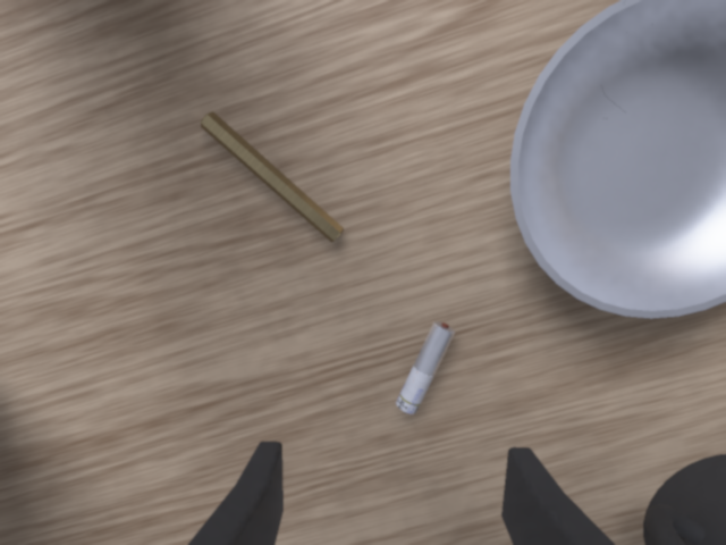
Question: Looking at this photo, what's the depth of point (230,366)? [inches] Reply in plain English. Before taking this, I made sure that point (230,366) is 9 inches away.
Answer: It's 9 inches away.

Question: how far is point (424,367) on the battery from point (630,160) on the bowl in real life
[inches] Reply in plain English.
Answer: I get 5 inches.

